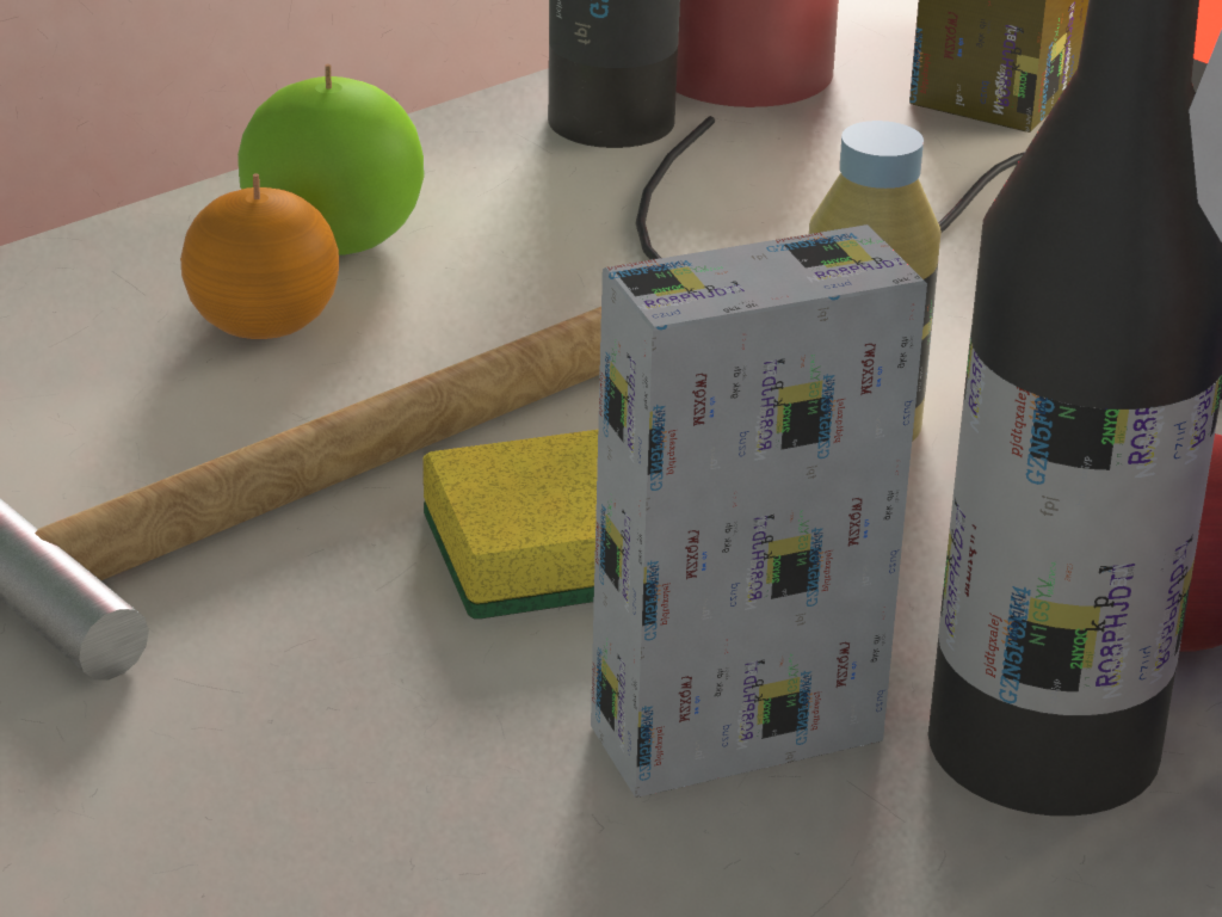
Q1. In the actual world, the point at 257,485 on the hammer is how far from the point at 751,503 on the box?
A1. 23.3 cm

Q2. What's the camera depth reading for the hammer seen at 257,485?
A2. 99.2 cm

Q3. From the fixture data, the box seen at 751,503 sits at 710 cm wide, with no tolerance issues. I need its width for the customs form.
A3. 710 cm can't be right. It looks like about 9.5 cm.

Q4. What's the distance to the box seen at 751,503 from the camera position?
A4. 83.2 cm

